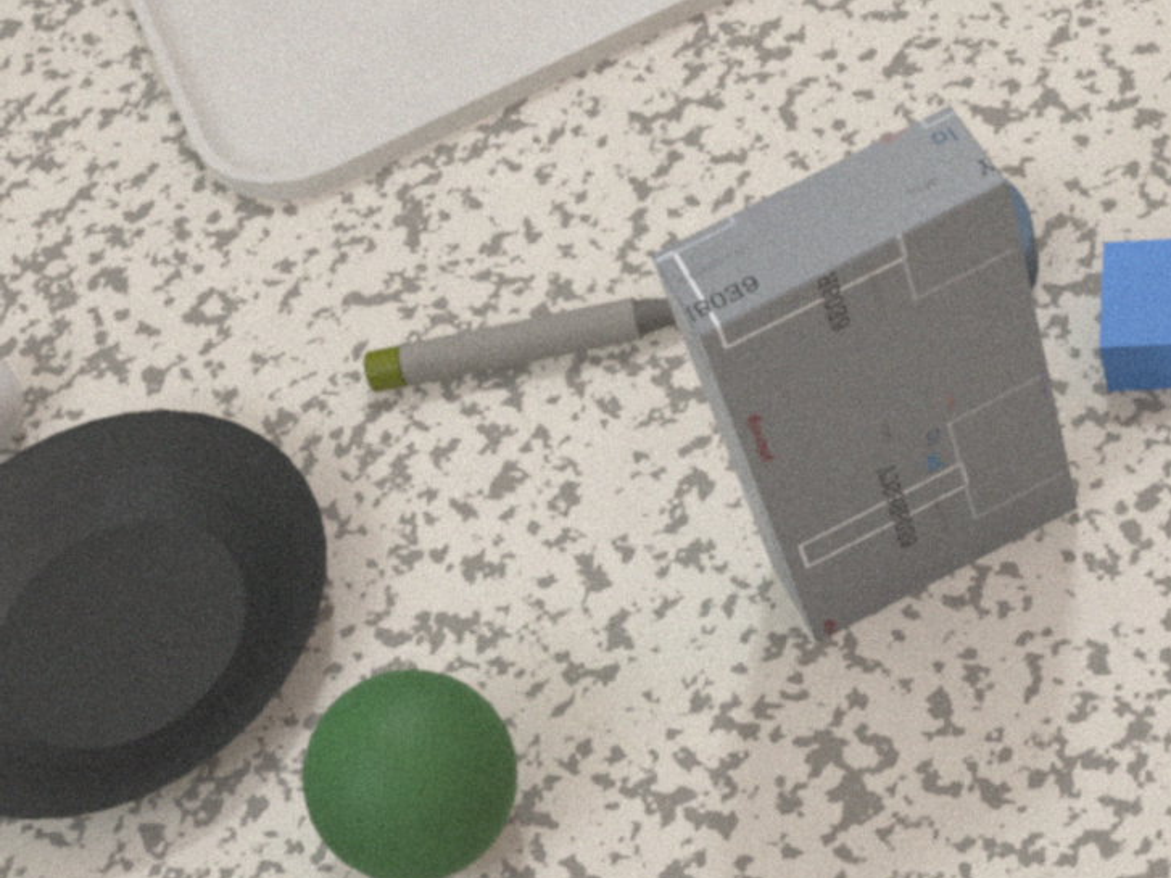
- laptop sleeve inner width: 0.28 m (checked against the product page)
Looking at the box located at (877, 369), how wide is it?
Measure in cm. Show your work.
Distance from the camera ≈ 80.0 cm
Edge pixels: (728, 451), (1032, 299)
Size in pixels = √((1032 − 728)² + (451 − 299)²) = 340 px
Focal length ≈ 2700 px
Actual size = distance from the camera × size in pixels / focal length = 80.0 × 340 / 2700 = 10.1 cm
